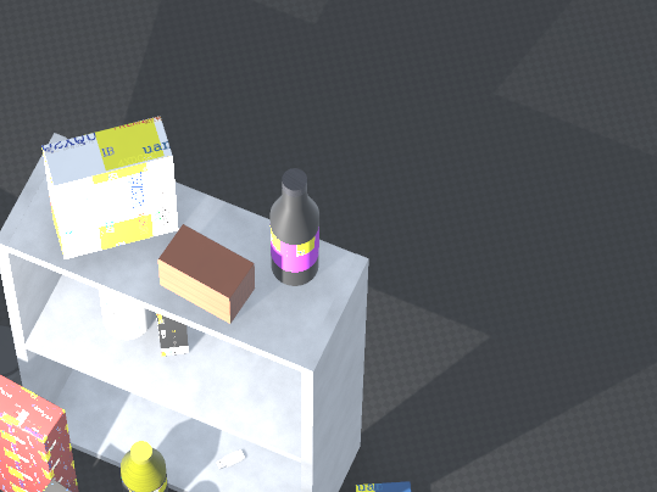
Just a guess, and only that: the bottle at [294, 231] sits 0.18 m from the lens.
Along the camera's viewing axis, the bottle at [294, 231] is 3.84 m out.
